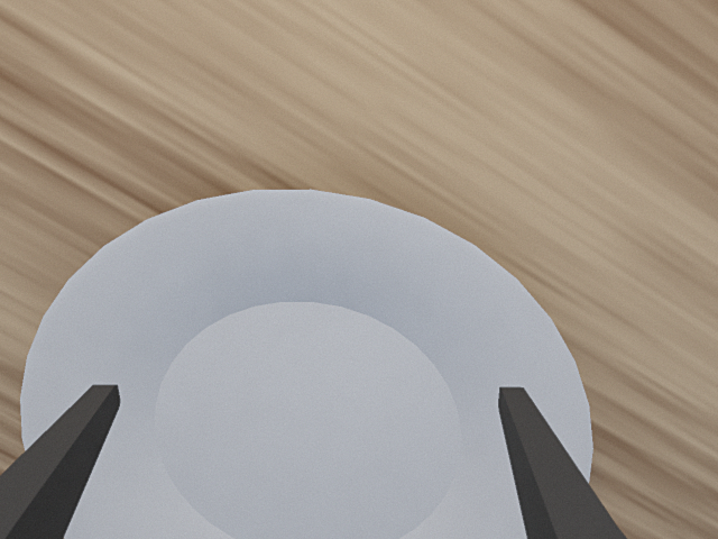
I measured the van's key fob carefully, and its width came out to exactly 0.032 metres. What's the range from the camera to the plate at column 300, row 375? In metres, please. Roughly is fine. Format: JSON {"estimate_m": 0.23}
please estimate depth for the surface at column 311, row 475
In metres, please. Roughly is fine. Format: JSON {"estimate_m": 0.25}
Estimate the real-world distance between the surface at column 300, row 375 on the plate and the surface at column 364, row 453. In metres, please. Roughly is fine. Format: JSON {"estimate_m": 0.04}
